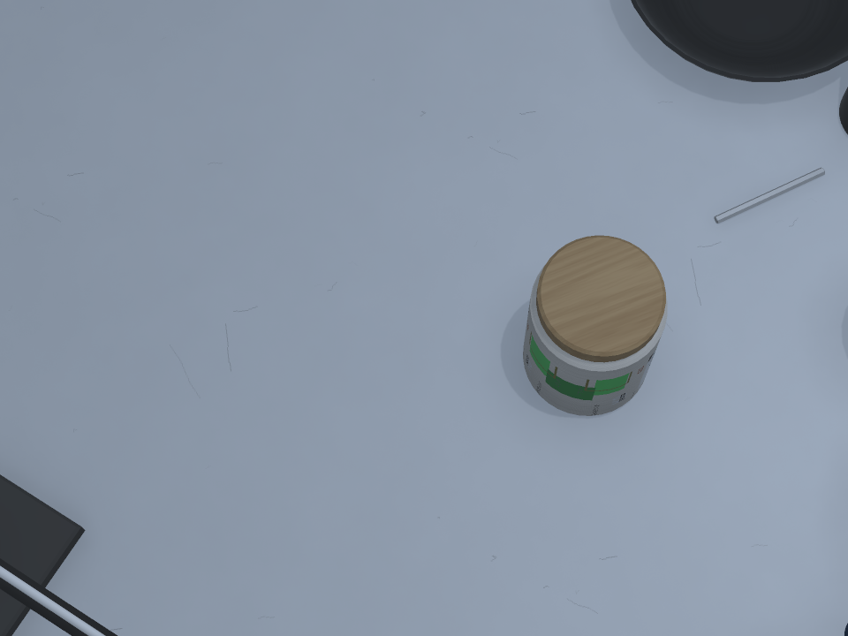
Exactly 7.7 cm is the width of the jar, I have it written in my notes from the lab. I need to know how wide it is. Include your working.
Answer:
True size = 7.7 cm, as given
Answer: 7.7 cm
